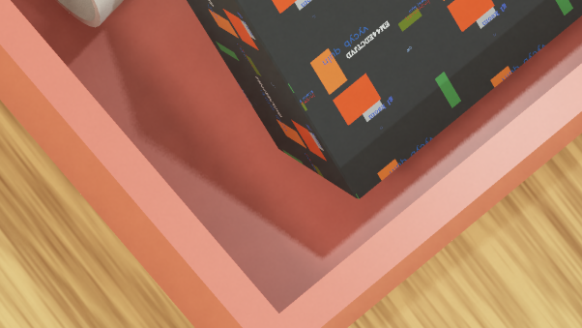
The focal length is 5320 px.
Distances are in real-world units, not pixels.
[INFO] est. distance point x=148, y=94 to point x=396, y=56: 0.11 metres
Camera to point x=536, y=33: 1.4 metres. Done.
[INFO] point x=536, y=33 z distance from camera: 1.4 metres
